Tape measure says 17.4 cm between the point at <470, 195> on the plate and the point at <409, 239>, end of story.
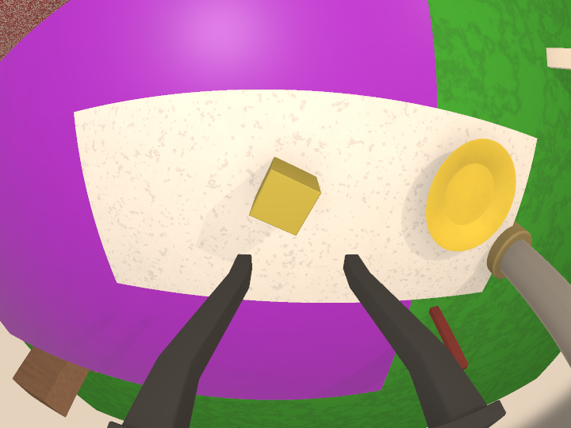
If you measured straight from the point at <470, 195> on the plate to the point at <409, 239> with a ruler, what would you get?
17.4 cm
